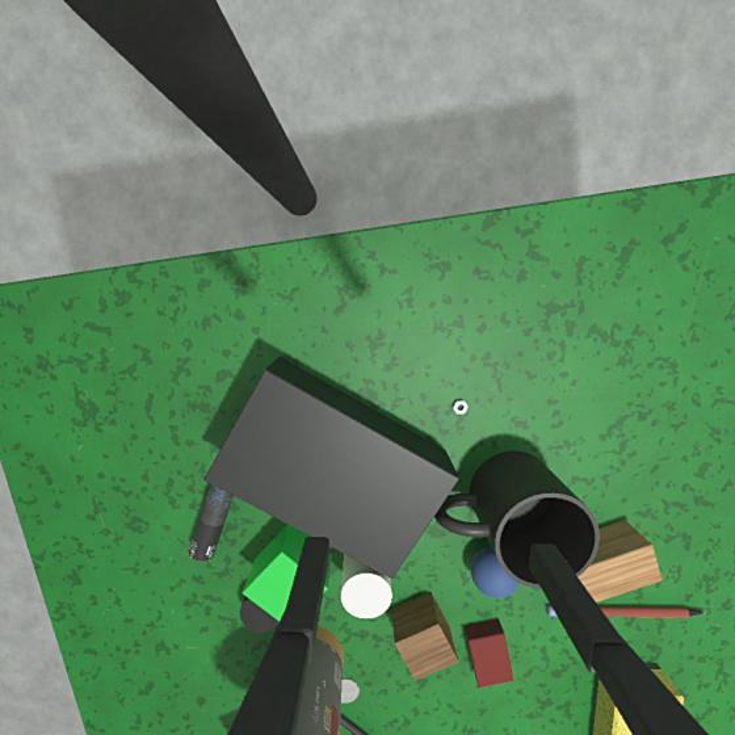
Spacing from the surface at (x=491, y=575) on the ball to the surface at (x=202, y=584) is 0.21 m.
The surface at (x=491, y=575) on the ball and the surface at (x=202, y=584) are 0.21 m apart.
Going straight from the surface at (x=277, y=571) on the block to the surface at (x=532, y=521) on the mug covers 0.18 m.
